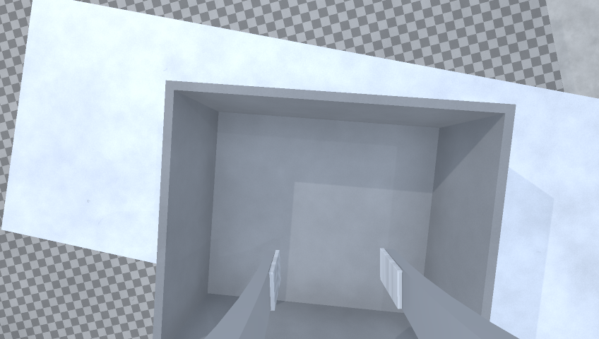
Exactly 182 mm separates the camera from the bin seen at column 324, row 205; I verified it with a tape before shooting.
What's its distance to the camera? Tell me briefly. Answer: According to the information above, 182 mm.
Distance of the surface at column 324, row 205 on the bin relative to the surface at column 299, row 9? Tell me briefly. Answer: 137 mm
